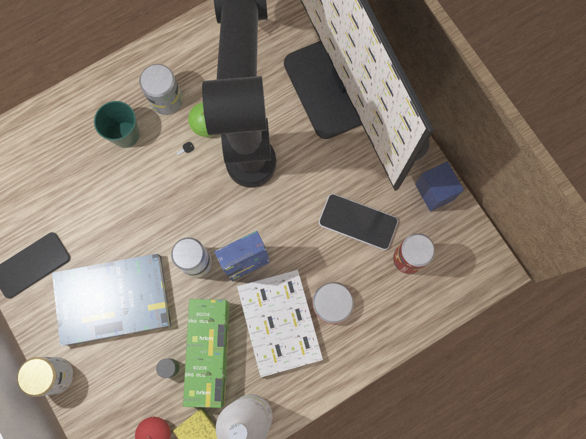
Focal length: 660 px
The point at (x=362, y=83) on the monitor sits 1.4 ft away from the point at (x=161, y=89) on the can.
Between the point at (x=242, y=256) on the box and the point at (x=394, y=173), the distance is 1.1 ft.
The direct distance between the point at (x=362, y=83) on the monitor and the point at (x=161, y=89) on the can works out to 1.4 ft.
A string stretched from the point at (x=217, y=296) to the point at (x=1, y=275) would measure 1.5 ft.
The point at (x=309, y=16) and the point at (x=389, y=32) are 0.6 ft apart.
